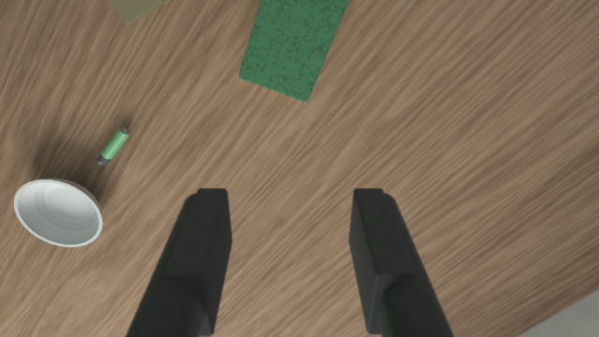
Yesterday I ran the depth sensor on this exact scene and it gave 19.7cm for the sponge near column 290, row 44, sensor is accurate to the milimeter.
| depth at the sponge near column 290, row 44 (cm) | 19.7 |
